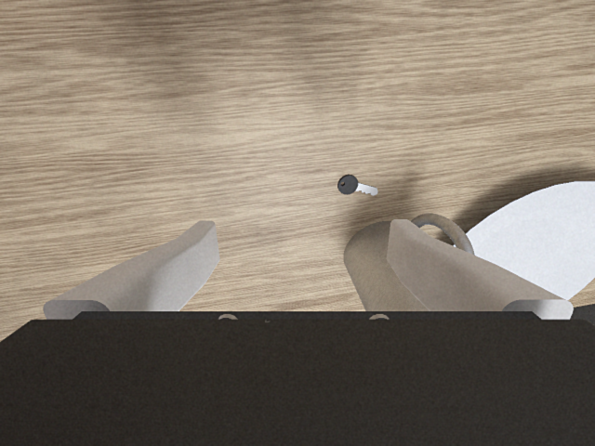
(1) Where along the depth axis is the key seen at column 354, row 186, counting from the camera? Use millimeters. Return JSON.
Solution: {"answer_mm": 234}
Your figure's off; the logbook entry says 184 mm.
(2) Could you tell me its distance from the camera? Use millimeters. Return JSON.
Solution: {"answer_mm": 184}
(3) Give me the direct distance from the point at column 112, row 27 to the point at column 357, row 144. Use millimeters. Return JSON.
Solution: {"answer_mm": 141}
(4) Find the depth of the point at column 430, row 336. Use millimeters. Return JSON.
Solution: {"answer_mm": 39}
